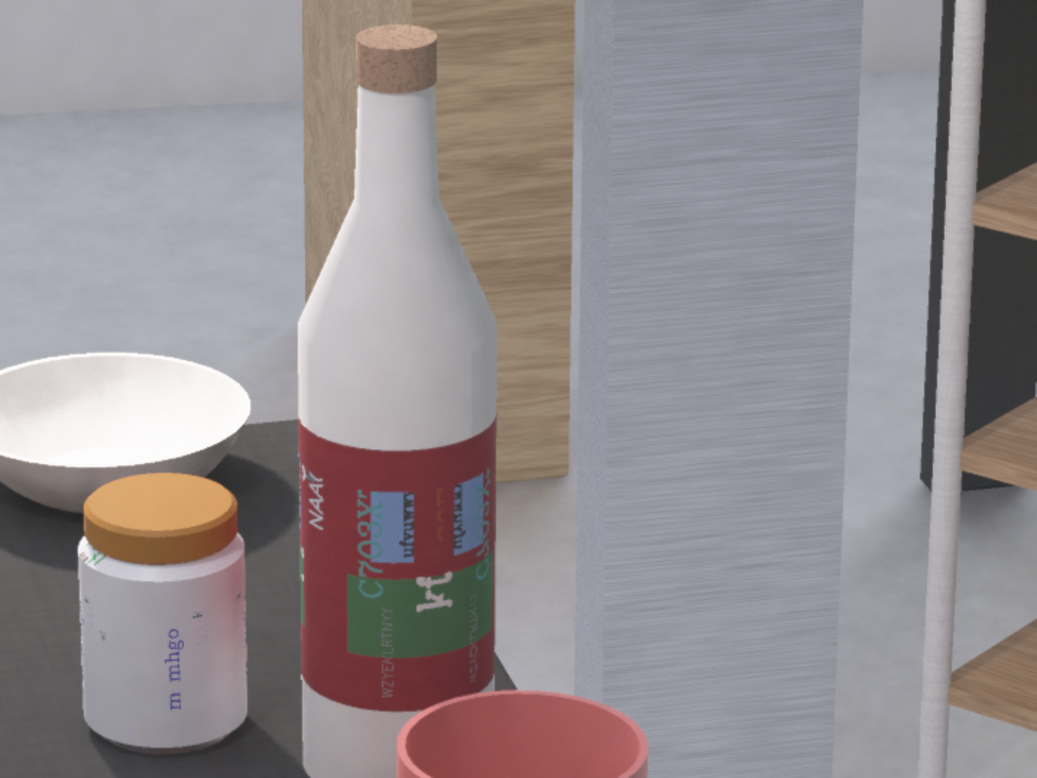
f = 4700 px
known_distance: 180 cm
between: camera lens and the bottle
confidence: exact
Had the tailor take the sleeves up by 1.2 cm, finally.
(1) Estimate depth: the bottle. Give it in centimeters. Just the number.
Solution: 180
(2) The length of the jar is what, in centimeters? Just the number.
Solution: 11
